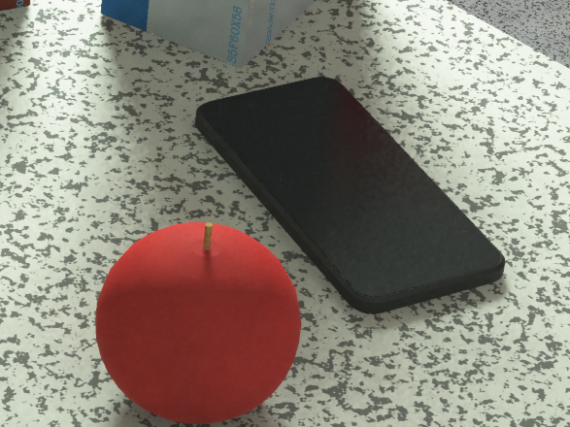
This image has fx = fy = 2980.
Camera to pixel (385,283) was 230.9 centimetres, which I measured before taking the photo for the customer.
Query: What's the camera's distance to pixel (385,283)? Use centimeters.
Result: 230.9
